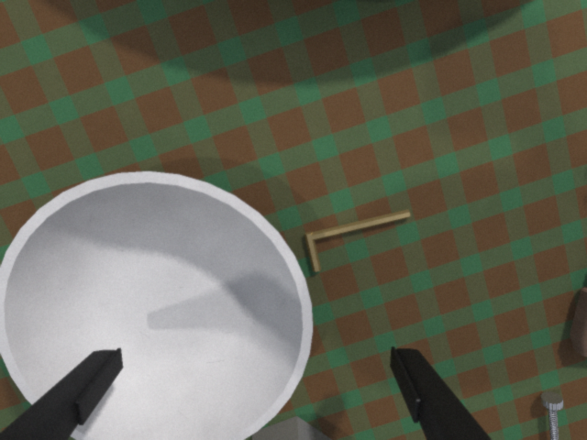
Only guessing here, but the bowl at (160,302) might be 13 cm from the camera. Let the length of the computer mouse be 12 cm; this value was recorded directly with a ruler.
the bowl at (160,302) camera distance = 14 cm
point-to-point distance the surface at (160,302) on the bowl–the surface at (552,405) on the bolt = 15 cm
